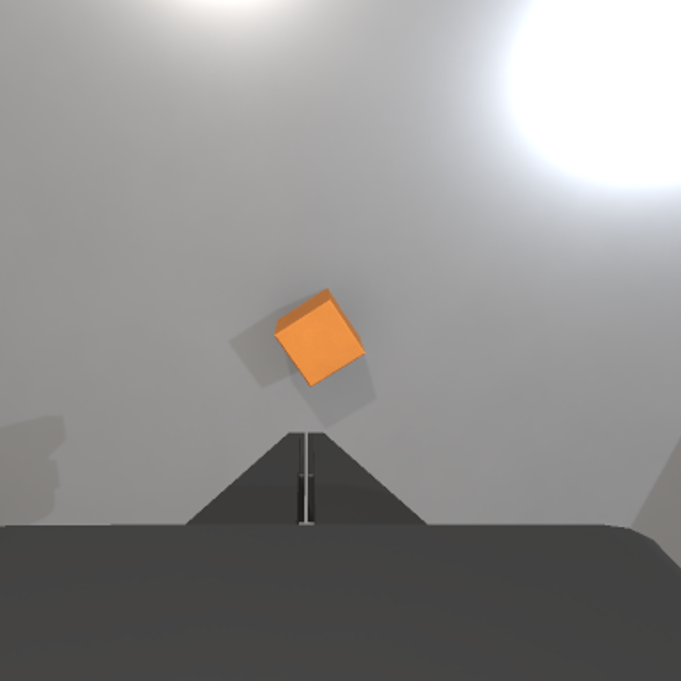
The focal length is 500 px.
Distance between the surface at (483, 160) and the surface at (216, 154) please 15.3 cm.
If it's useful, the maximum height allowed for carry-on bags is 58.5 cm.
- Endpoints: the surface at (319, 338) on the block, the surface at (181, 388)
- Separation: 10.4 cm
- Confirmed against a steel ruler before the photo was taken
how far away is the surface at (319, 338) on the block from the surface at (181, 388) 10.4 cm.
